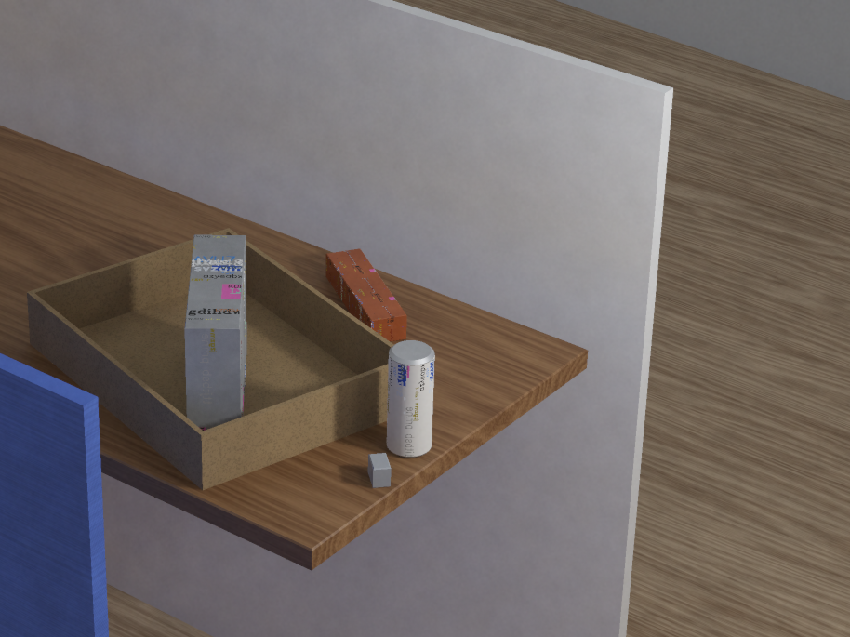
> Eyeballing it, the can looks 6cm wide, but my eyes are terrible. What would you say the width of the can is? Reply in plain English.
Somewhere near 5cm.
